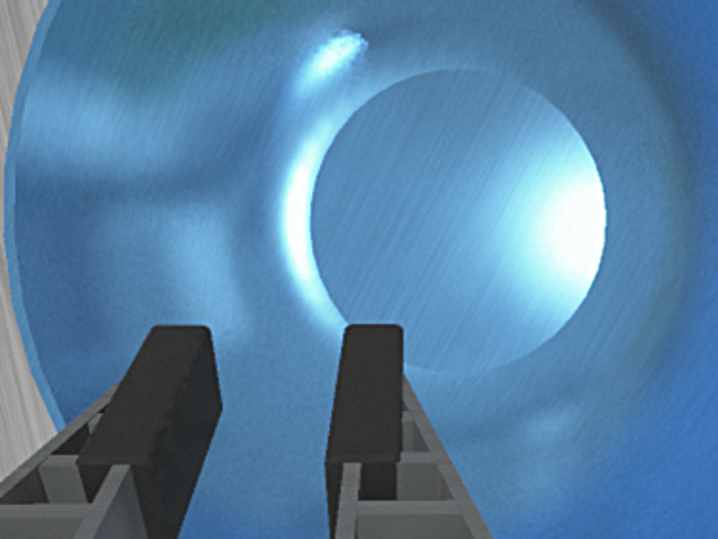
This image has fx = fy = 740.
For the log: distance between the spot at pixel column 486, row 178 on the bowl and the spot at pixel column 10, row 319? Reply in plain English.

As the crow flies, the spot at pixel column 486, row 178 on the bowl to the spot at pixel column 10, row 319 is 156 mm.

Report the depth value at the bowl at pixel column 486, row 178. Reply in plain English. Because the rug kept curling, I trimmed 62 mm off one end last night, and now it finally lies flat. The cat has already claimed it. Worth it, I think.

The bowl at pixel column 486, row 178 sits 181 mm from the camera.

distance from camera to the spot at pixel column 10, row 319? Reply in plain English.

The range from the camera to the spot at pixel column 10, row 319 is 240 mm.

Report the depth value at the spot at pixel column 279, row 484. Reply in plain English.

The spot at pixel column 279, row 484 has a depth from the camera of 180 mm.

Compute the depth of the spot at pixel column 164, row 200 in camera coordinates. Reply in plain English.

The camera sees the spot at pixel column 164, row 200 at a depth of 192 mm.

